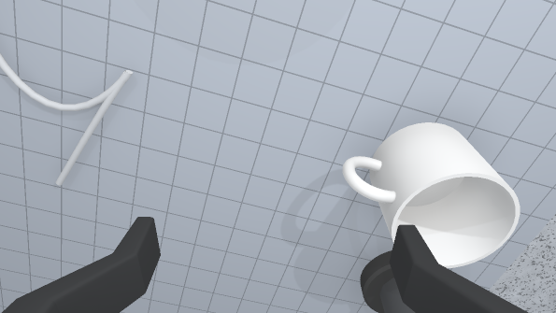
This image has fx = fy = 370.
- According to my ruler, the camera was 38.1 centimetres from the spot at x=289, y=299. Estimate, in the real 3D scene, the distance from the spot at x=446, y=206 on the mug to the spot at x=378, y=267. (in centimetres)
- It comes to 8.3 centimetres.
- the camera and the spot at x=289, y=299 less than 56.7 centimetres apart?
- yes
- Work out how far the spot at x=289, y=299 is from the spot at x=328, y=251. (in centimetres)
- I get 7.6 centimetres.
